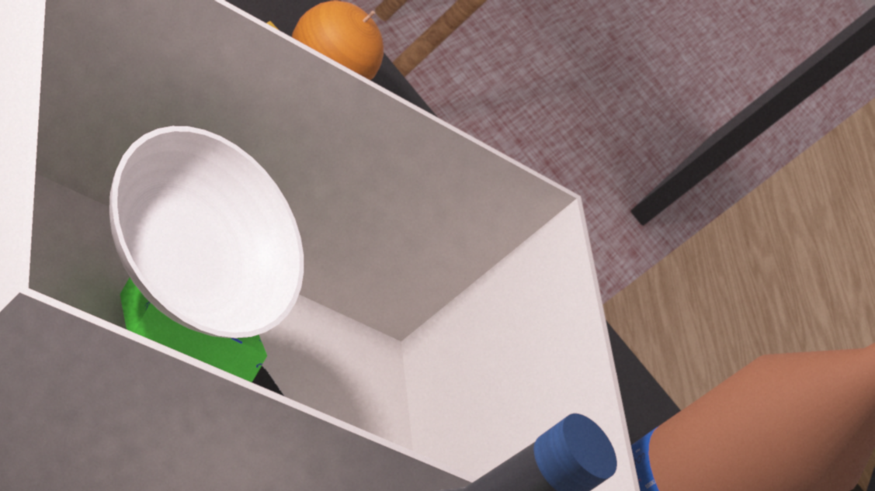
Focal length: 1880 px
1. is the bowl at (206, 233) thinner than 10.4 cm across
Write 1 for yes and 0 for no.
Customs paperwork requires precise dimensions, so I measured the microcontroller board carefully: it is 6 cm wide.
0
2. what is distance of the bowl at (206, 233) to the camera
About 103.8 cm
